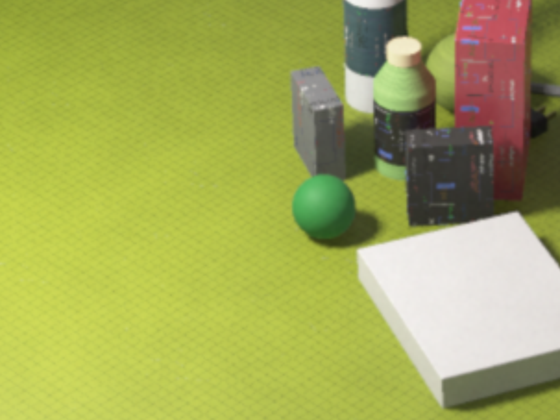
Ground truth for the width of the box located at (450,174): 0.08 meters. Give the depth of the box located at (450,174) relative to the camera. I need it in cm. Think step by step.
Physical span = 8.0 cm (given)
Edges: (408, 177), (493, 175)
Span in pixels = sqrt((493 - 408)^2 + (177 - 175)^2) = 85 px
Focal length ≈ 2750 px
Distance = focal length * physical span / span in pixels = 2750 * 8.0 / 85 = 258.8 cm
